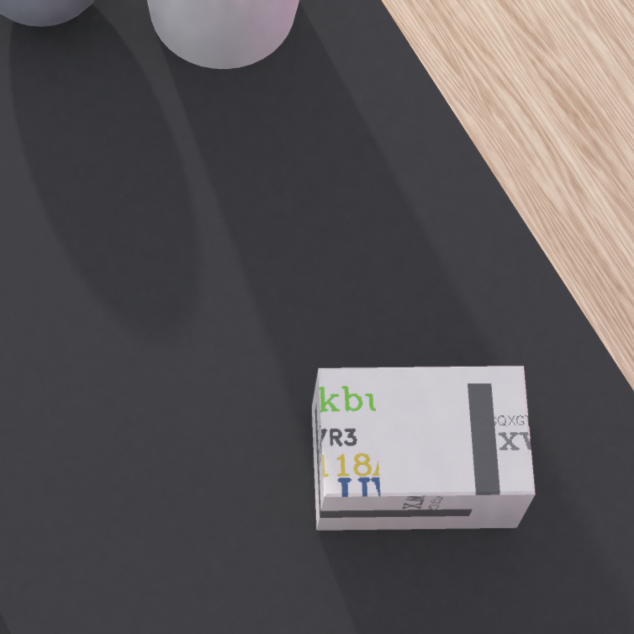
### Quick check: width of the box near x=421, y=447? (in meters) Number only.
0.063

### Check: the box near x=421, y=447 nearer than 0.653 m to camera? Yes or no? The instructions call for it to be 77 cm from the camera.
Yes

